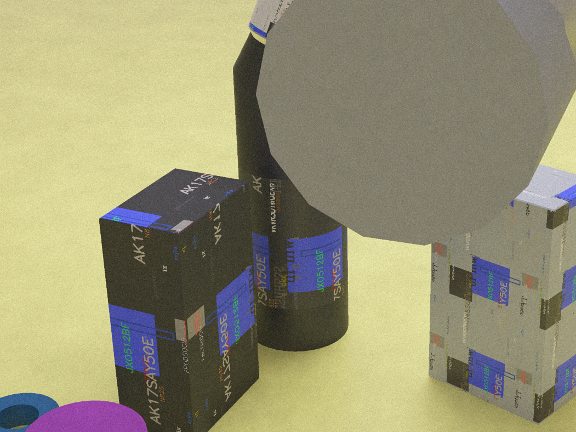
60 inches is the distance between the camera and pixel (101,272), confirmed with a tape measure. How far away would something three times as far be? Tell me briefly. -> That comes to 180 inches.
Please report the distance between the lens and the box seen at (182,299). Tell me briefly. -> That's 43.3 inches.
